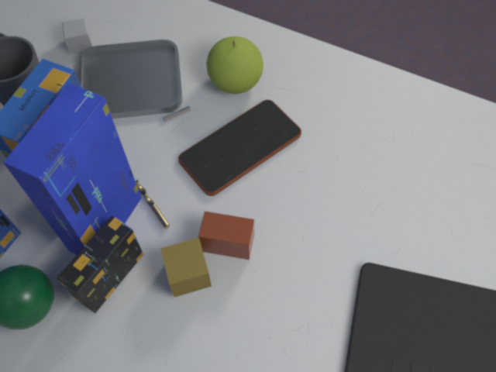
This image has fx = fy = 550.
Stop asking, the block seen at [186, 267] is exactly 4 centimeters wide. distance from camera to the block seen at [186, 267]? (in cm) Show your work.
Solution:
Physical size ≈ 4.0 cm, as given
Opposite edges: (166, 273), (205, 261)
Size in pixels = √((205 - 166)² + (273 - 261)²) = 41 px
Distance = focal length · physical size / size in pixels = 550 · 4.0 / 41 = 53.7 cm
